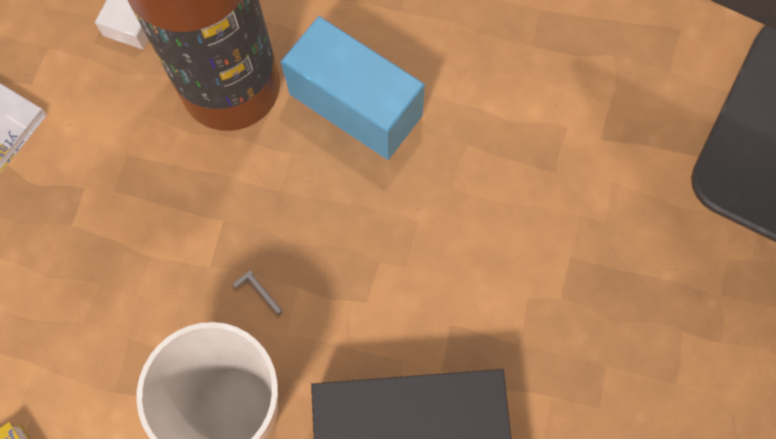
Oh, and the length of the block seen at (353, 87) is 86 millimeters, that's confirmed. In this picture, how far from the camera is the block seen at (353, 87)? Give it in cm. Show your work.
Real size = 8.6 cm, as given
Edges: (293, 46), (413, 126)
Size in pixels = √((413 − 293)² + (126 − 46)²) = 144 px
Focal length ≈ 900 px
Depth = focal length × real size / size in pixels = 900 × 8.6 / 144 = 53.8 cm
